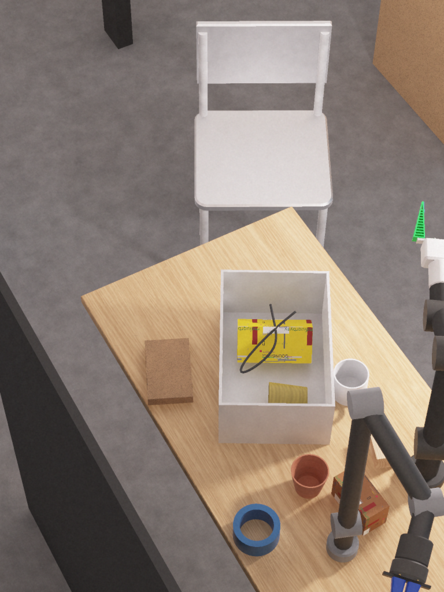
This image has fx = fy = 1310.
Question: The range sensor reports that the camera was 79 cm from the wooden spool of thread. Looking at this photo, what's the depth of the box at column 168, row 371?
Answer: The depth is 314 cm.

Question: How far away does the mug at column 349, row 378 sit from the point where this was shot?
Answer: Around 316 cm.

